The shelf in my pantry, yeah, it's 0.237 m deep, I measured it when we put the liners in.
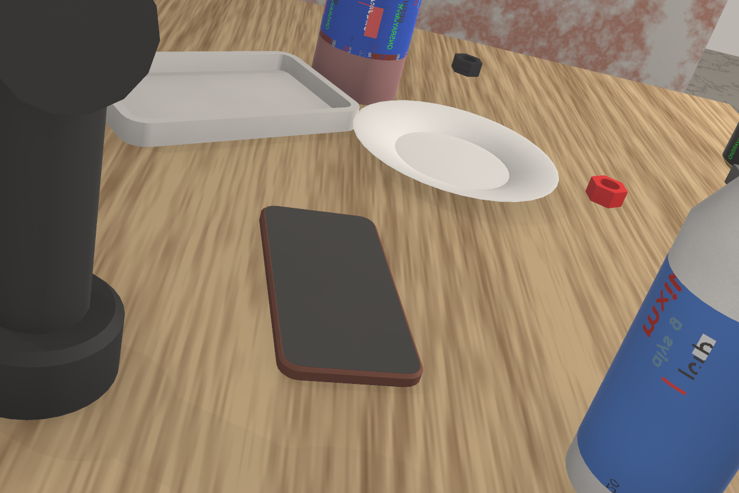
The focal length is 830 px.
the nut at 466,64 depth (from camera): 0.813 m
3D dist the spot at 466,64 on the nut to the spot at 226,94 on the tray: 0.279 m
